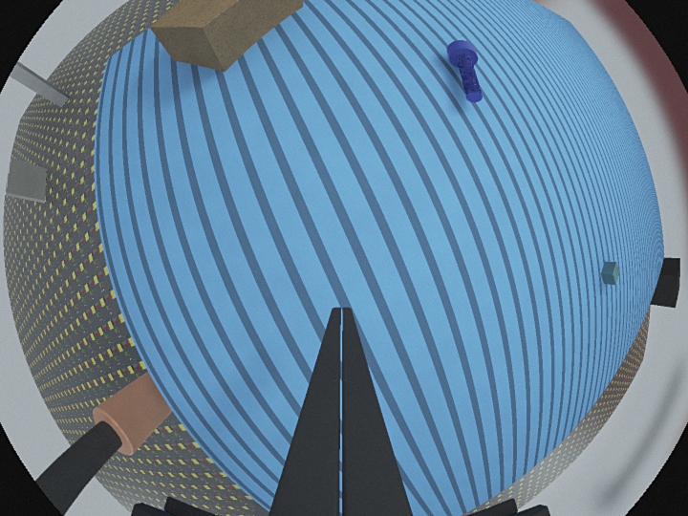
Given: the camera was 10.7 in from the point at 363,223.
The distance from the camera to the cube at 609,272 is 11.6 in.
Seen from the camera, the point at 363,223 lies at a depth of 10.7 in.
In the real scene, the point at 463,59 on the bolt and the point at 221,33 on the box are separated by 14.3 in, point to point.
